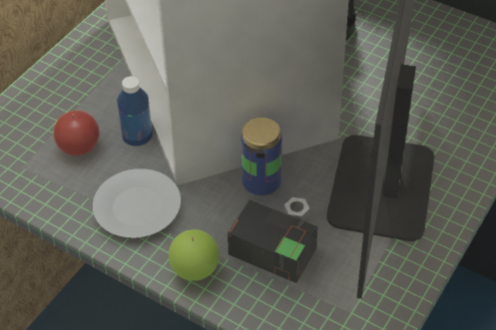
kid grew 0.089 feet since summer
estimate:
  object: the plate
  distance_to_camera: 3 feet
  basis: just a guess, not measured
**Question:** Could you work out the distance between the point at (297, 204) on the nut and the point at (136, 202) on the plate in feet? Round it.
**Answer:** 1 foot

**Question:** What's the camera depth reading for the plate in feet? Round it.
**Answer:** 6 feet

